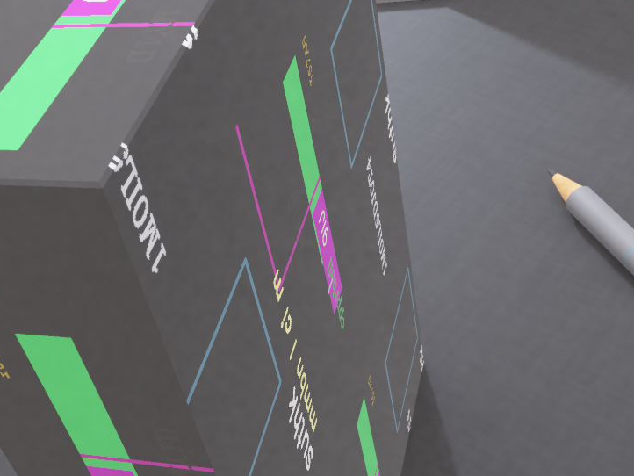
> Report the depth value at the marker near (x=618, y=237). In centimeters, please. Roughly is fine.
51 centimetres
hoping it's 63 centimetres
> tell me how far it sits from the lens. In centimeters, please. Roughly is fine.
51 centimetres
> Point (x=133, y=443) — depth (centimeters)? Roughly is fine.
22 centimetres
